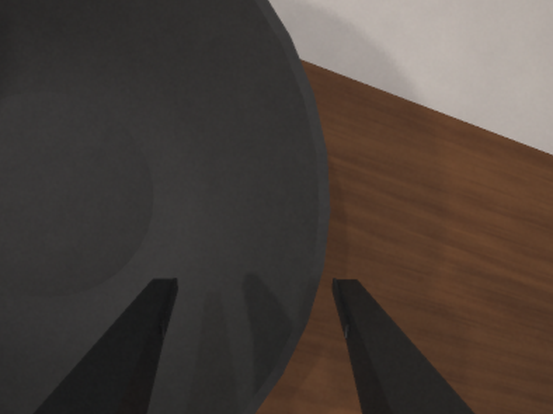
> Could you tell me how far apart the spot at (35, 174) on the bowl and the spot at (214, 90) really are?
About 7.2cm
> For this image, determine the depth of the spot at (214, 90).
About 12.8cm
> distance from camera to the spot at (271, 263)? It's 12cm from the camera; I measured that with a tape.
12cm
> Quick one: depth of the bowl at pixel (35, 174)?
About 13.6cm
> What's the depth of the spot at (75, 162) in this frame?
About 13.8cm
